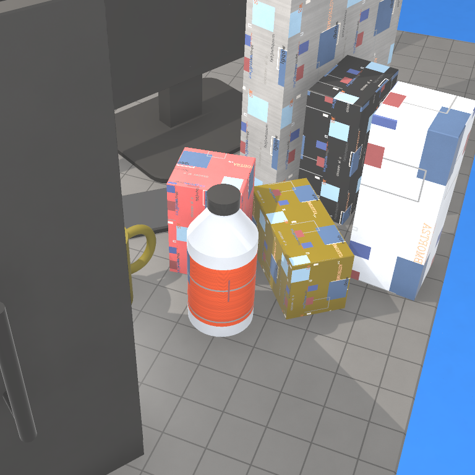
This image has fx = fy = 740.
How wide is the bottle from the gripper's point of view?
About 6.5 centimetres.
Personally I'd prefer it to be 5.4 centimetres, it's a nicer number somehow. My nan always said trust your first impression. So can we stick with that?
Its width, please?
About 6.5 centimetres.
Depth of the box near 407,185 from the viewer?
About 68.5 centimetres.
